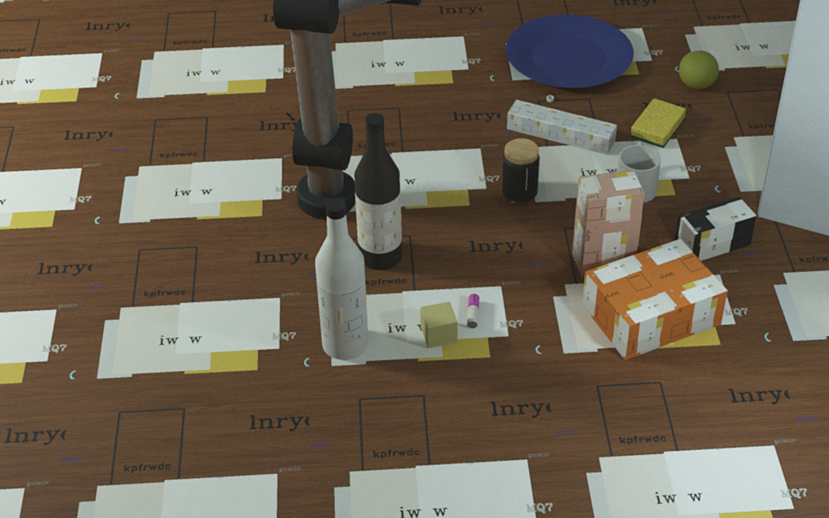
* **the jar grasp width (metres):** 0.06
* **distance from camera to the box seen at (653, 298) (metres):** 2.27
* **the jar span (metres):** 0.12
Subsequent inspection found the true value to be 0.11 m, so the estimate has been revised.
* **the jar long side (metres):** 0.11
